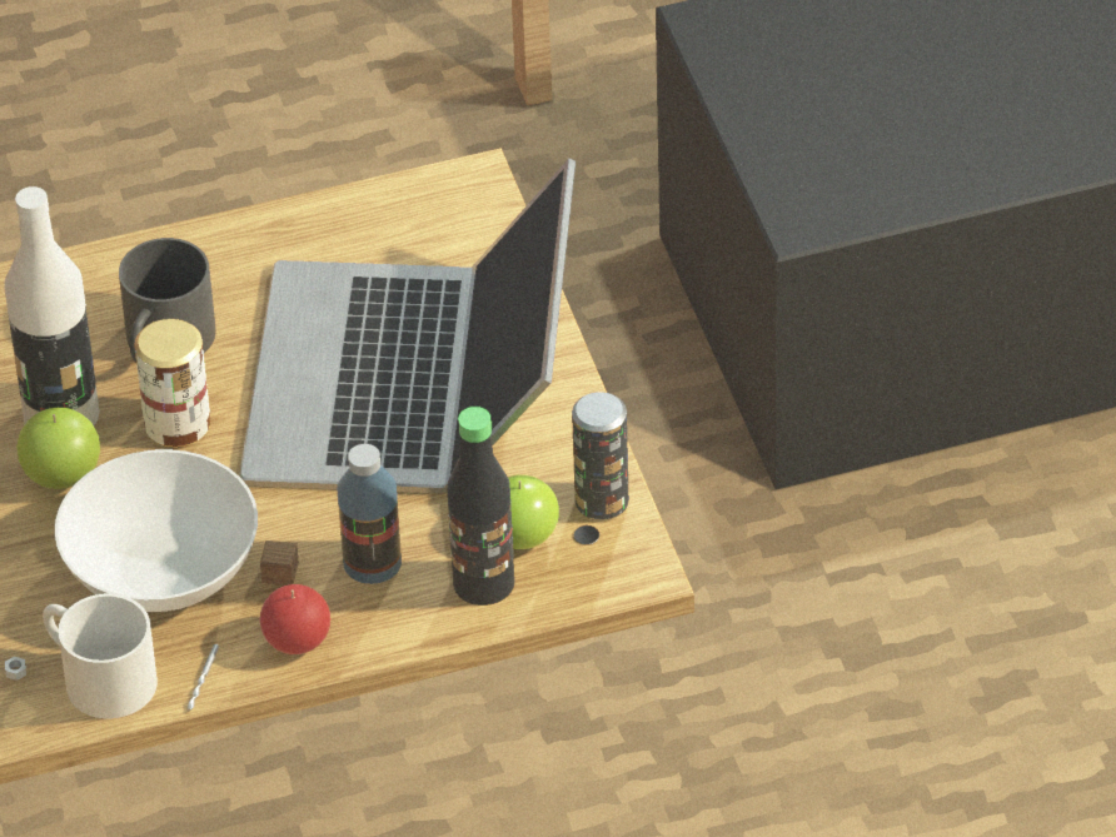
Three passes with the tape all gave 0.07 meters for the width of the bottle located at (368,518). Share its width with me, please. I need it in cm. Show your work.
True span = 7.0 cm (your figure)
Answer: 7.0 cm
